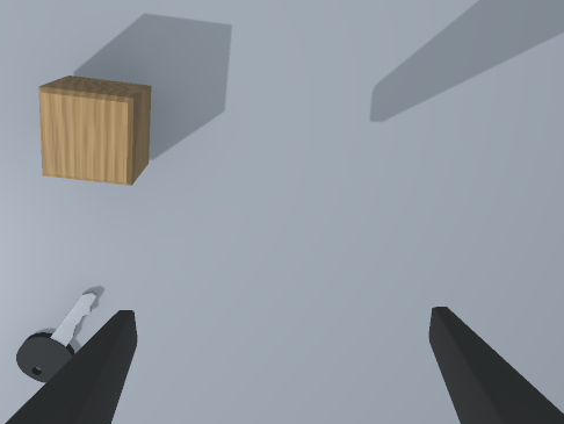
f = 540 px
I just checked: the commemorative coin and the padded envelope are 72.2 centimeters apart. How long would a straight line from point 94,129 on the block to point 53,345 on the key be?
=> I'd say 10.3 centimeters.
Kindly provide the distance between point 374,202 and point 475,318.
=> That's roughly 6.8 centimeters.
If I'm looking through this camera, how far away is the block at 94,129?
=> I'd estimate 16 centimeters.
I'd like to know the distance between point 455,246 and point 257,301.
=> They're about 8.1 centimeters apart.
